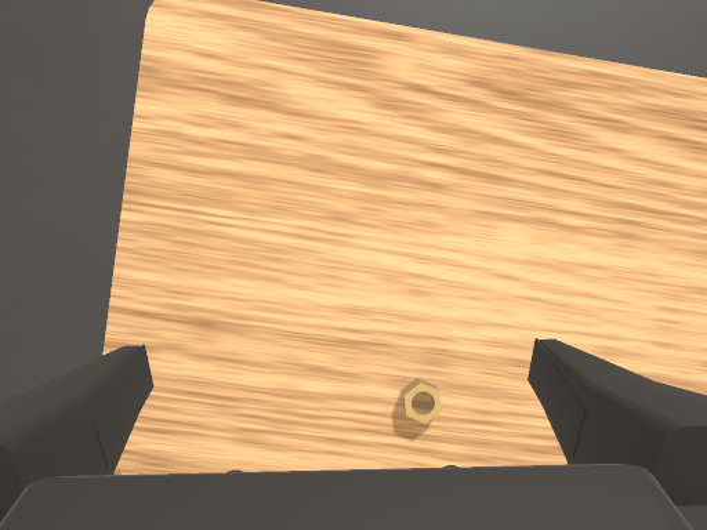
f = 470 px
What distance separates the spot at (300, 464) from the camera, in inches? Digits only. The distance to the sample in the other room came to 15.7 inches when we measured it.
6.8
